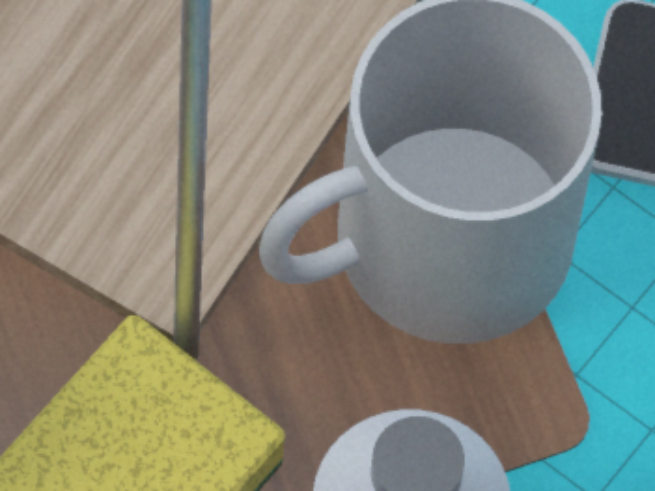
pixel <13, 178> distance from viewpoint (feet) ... 6
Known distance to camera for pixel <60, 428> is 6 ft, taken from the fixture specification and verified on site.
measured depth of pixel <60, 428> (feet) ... 6
